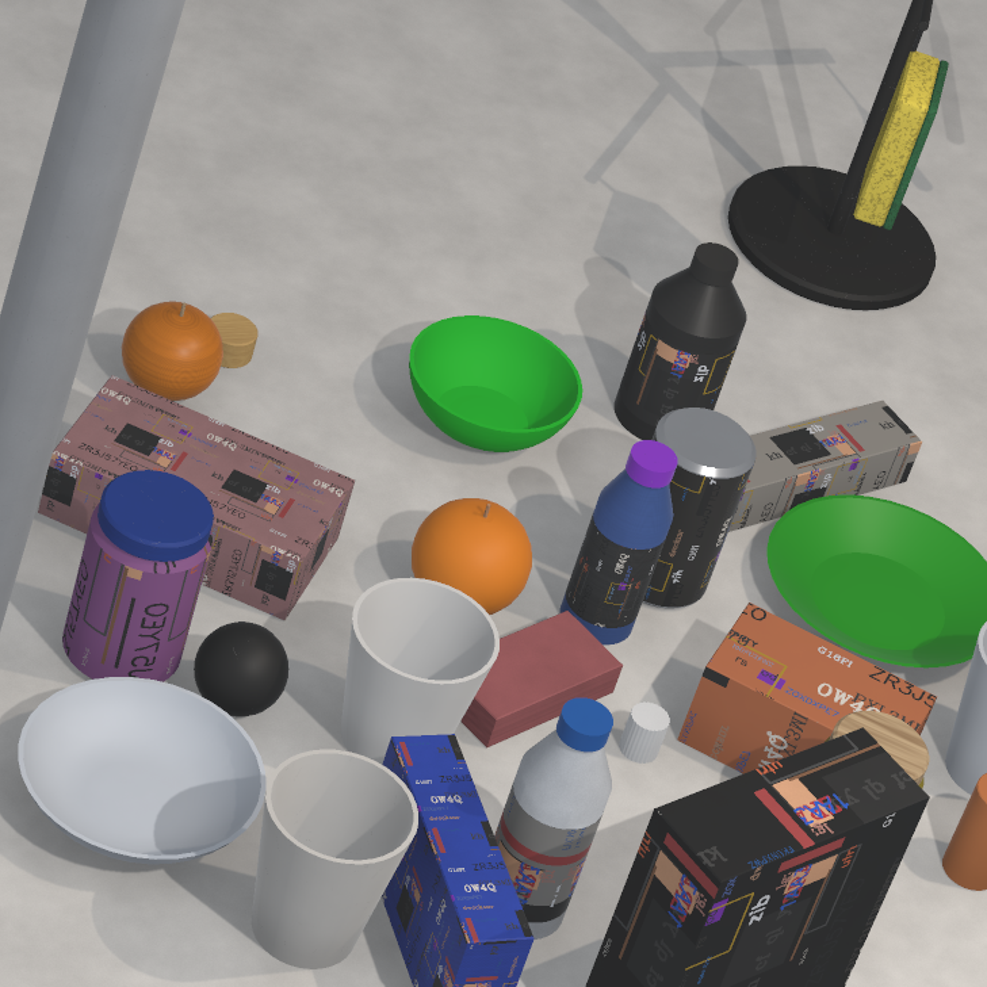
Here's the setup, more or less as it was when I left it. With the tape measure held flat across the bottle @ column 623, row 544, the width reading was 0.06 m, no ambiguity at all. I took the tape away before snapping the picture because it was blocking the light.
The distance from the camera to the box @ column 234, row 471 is 3.06 m.
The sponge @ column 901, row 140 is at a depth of 3.24 m.
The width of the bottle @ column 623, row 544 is 0.06 m.
